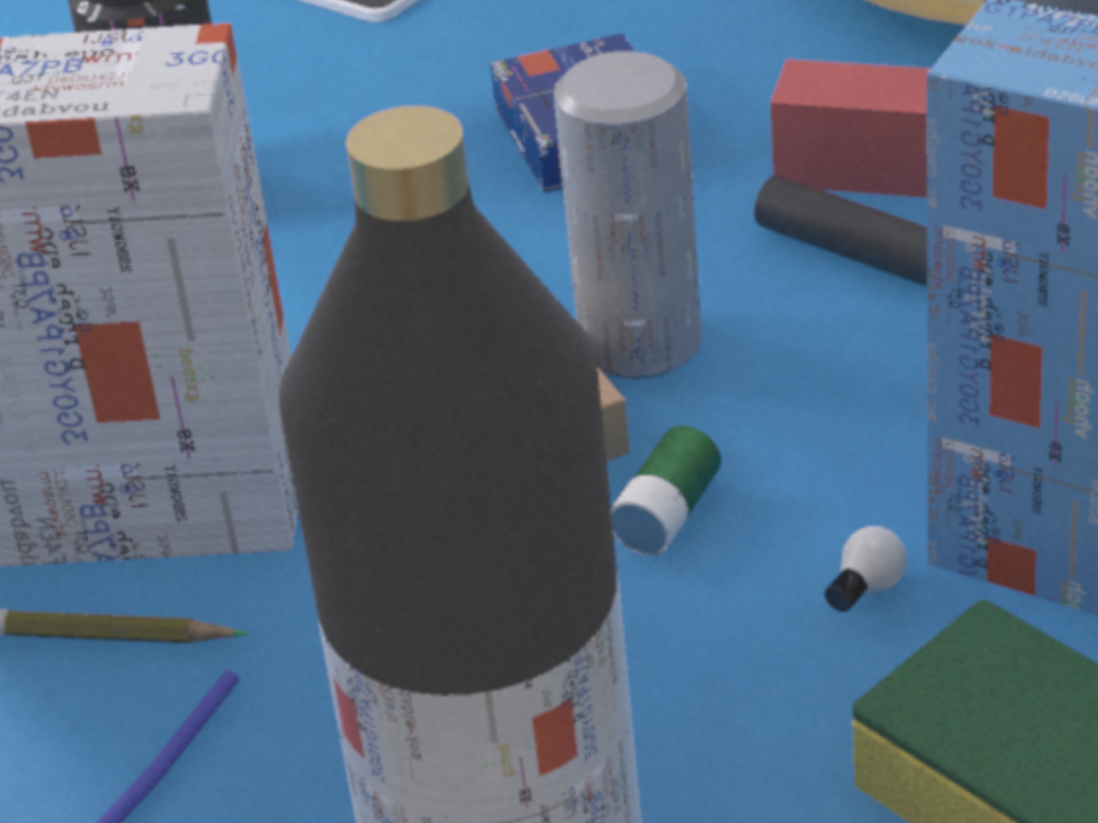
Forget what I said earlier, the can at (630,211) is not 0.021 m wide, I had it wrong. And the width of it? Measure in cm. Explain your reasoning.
Distance ~ 102.4 cm
Edges: (566, 220), (692, 209)
Size in pixels = sqrt((692 - 566)**2 + (220 - 209)**2) = 126 px
Focal length ~ 2520 px
Actual size = distance * size in pixels / focal length = 102.4 * 126 / 2520 = 5.1 cm
